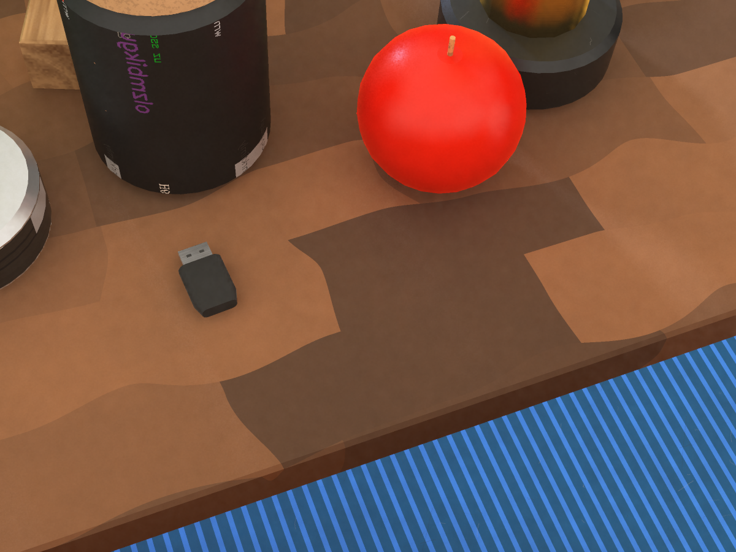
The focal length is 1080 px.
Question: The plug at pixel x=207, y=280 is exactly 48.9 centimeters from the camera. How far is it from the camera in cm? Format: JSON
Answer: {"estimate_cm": 48.9}

